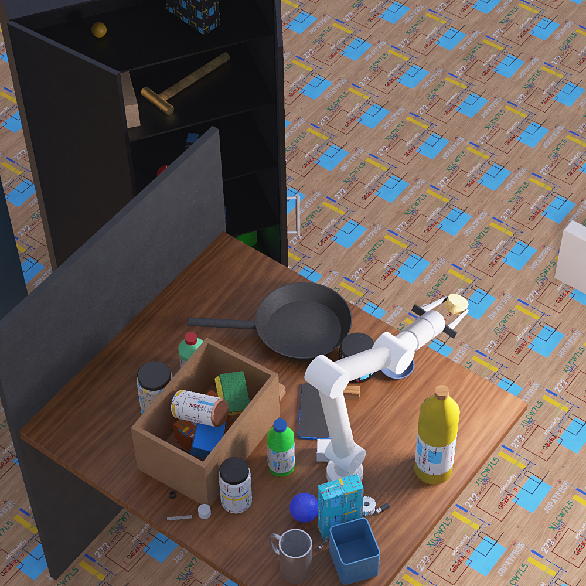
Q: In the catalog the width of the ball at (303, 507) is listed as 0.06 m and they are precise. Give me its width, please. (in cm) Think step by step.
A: Real size = 6.0 cm (from the question)
No estimate is needed, so the answer is 6.0 cm.
